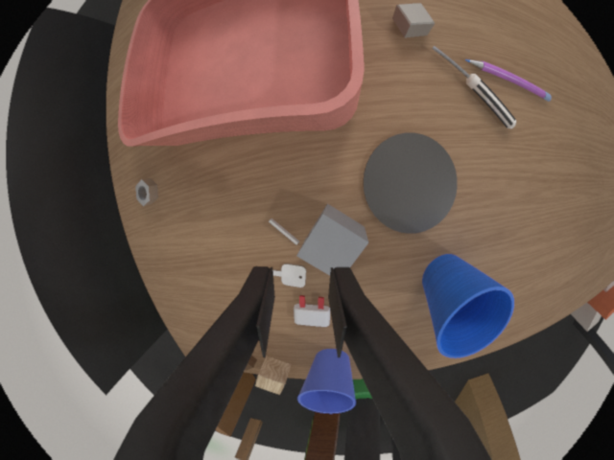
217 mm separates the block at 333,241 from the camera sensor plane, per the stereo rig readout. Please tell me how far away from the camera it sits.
217 mm
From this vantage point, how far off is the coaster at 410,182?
230 mm
